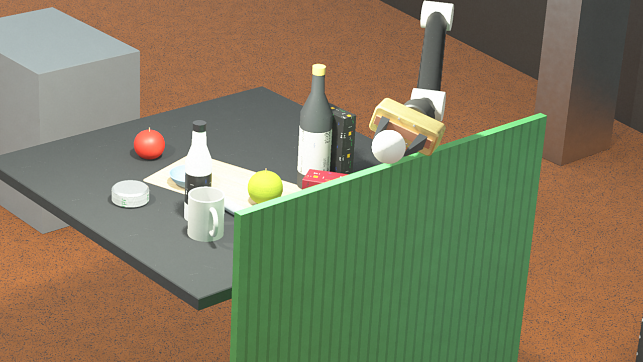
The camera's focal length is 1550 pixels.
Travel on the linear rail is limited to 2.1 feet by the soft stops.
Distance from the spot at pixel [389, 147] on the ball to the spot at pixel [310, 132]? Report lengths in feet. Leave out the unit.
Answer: 1.9
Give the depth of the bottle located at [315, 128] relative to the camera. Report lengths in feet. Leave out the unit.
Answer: 11.8
